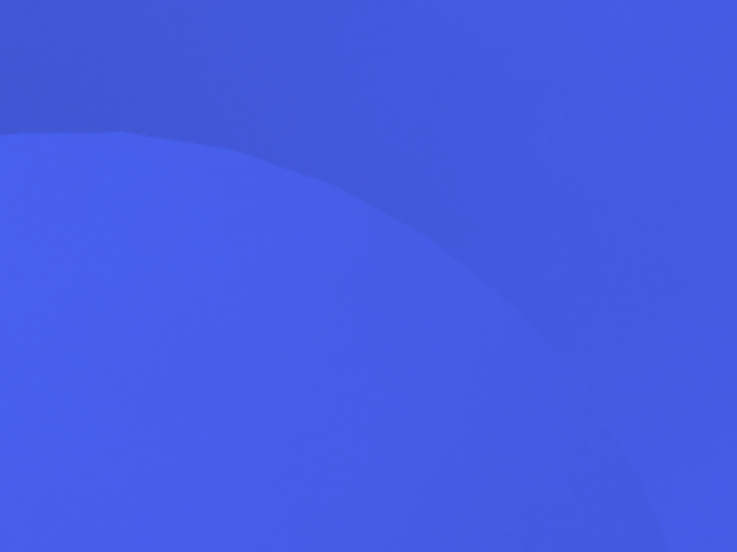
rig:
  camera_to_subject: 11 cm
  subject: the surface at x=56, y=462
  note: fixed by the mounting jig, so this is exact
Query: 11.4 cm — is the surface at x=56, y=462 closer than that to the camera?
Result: Yes
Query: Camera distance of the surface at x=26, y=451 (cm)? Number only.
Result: 11
